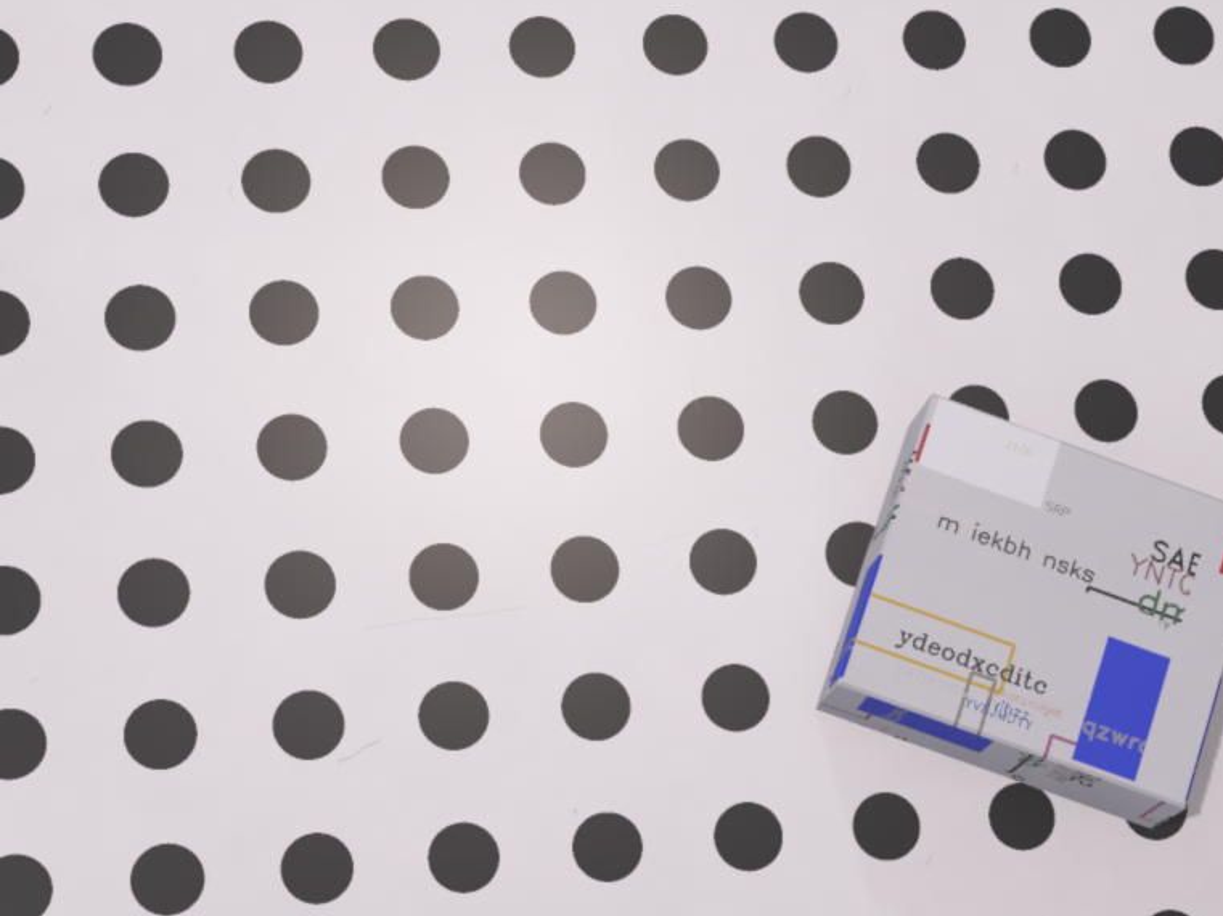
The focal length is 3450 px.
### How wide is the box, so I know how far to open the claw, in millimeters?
85

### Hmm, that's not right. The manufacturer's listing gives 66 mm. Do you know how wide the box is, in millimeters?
66

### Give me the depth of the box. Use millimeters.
599

